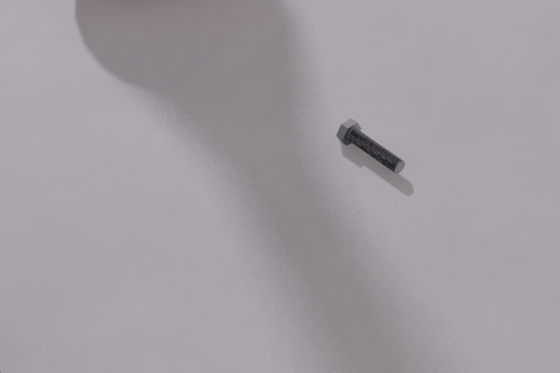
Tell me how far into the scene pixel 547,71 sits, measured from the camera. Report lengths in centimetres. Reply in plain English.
That's 48.6 cm.
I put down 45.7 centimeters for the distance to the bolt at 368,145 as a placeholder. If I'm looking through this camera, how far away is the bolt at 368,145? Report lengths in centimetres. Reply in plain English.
The depth is 44.1 cm.
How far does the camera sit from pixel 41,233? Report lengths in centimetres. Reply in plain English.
About 41.6 cm from the camera.
